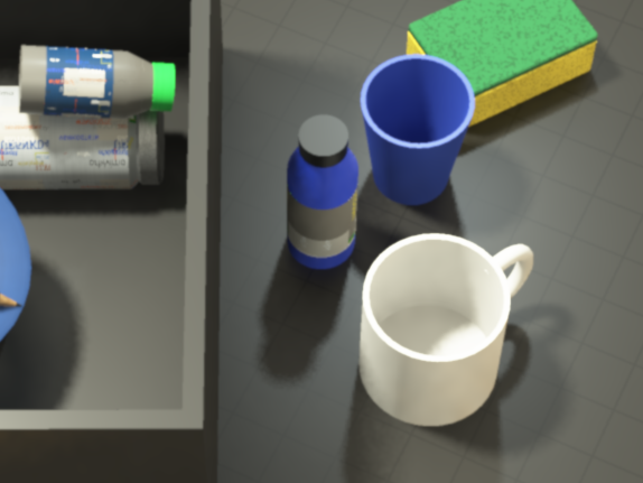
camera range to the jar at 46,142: 1.32 metres.
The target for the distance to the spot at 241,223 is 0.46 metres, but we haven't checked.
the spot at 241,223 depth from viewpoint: 1.37 metres.
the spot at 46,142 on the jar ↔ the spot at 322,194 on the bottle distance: 0.18 metres.
